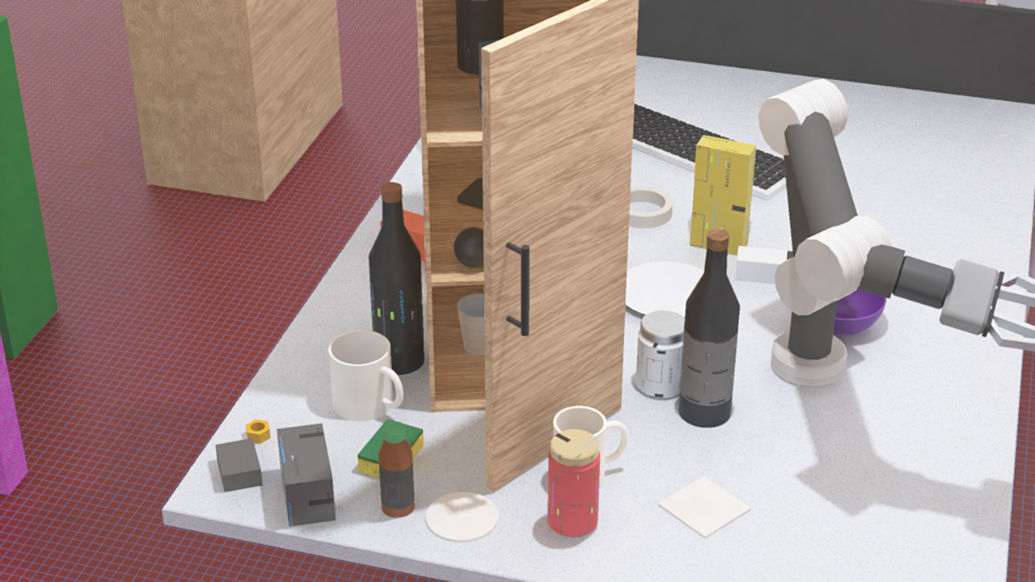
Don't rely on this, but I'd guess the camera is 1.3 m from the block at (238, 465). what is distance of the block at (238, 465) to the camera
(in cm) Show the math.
Real size ≈ 5.3 cm
Edge pixels: (219, 468), (258, 461)
Size in the image = √((258 - 219)² + (468 - 461)²) = 40 px
Focal length ≈ 1740 px
Depth = focal length × real size / size in the image = 1740 × 5.3 / 40 = 230.6 cm
